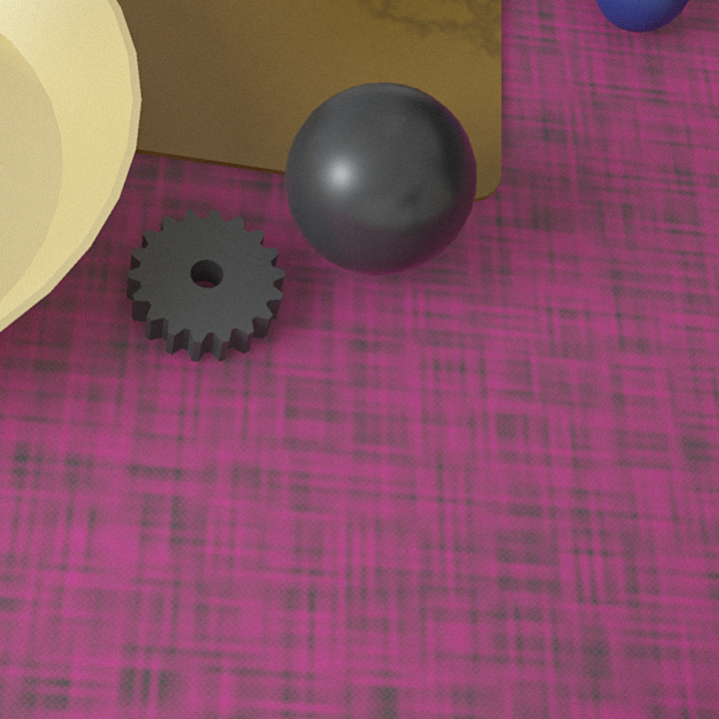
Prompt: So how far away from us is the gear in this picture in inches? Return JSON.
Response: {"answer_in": 17}

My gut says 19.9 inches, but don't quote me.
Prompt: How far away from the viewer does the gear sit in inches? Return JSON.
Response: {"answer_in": 17}

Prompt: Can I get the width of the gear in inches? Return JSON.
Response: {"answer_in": 2.1}

